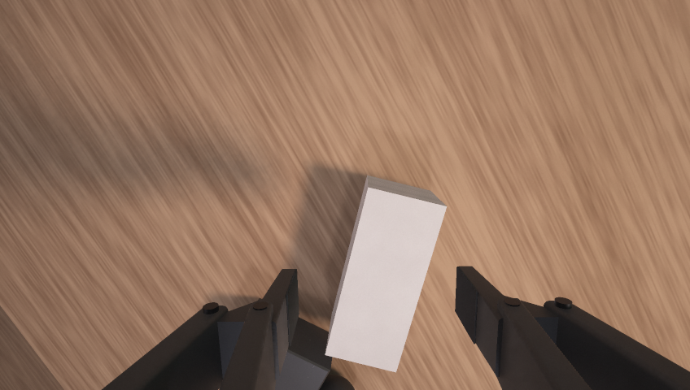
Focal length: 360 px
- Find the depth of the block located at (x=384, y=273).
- ~22.7 centimeters
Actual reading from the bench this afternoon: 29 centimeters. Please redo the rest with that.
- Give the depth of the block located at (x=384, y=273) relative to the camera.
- 29 centimeters
